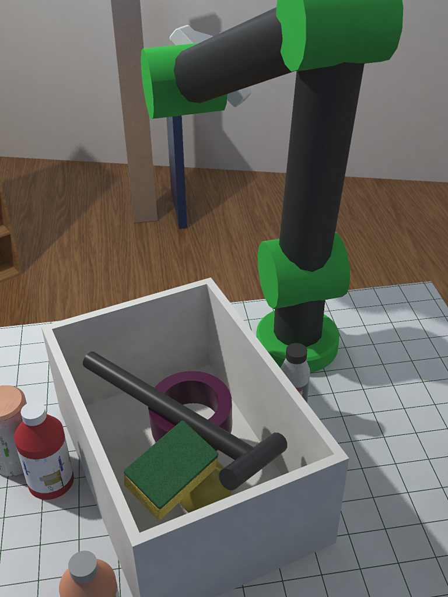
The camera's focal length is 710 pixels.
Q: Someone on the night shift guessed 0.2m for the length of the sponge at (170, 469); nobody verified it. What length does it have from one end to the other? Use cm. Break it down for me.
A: Depth ≈ 84.4 cm
Endpoints: (137, 498), (202, 438)
Apparent size = sqrt((202 - 137)^2 + (498 - 438)^2) = 88 px
Actual size = depth * apparent size / focal length = 84.4 * 88 / 710 = 10.5 cm
